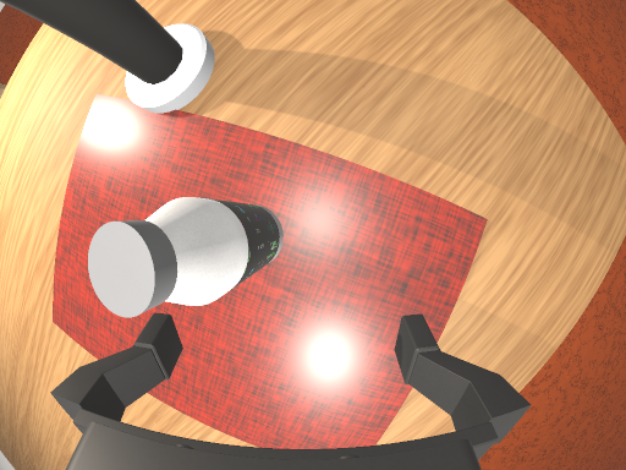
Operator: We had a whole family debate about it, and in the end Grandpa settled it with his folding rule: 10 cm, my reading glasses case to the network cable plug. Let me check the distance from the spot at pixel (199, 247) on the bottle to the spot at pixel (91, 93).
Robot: 30 cm
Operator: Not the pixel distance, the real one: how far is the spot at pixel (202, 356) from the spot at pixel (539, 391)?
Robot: 149 cm
